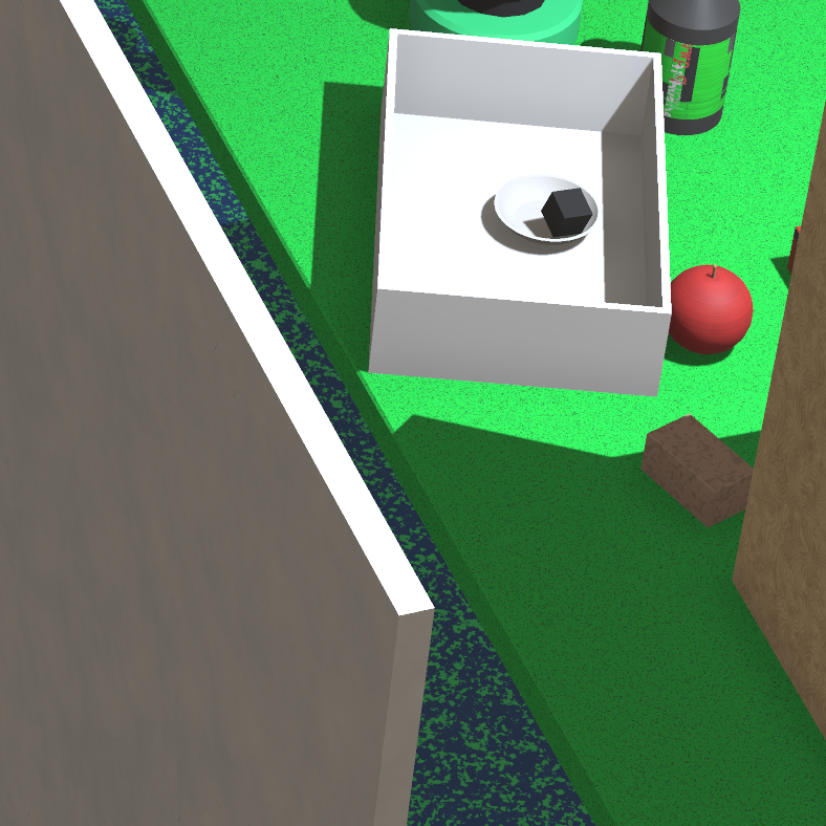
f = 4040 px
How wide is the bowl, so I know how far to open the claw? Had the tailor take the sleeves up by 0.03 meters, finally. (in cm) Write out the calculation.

Depth ≈ 291.5 cm
Endpoints: (496, 209), (601, 209)
Size in the image = 601 − 496 = 105 px
True size = depth × size in the image / focal length = 291.5 × 105 / 4040 = 7.6 cm
